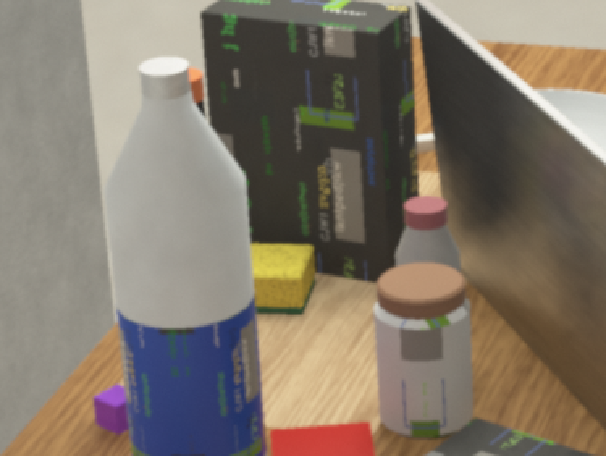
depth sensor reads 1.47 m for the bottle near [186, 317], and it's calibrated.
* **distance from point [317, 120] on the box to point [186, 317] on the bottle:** 0.39 m.
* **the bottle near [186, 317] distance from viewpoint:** 1.47 m.
